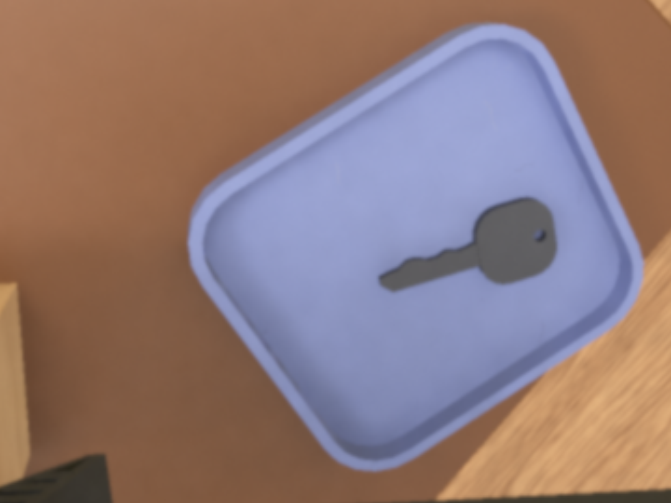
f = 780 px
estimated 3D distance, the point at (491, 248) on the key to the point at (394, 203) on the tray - 3.3 cm
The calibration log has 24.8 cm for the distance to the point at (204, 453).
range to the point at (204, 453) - 24.8 cm
